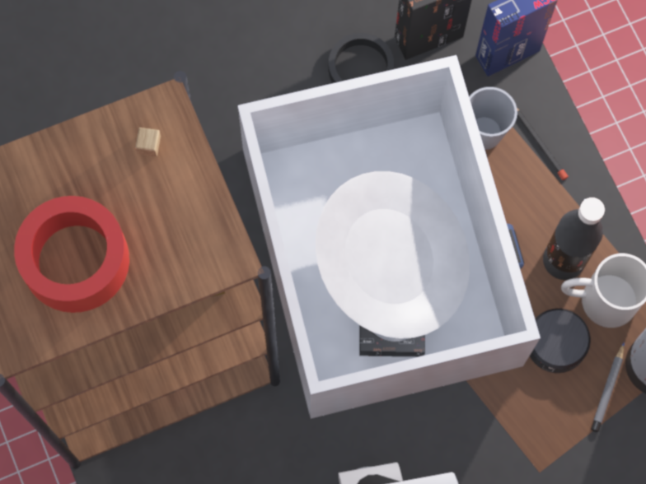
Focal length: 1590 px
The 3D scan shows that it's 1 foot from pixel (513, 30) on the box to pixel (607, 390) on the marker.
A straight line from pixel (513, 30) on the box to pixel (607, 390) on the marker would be 1 foot long.
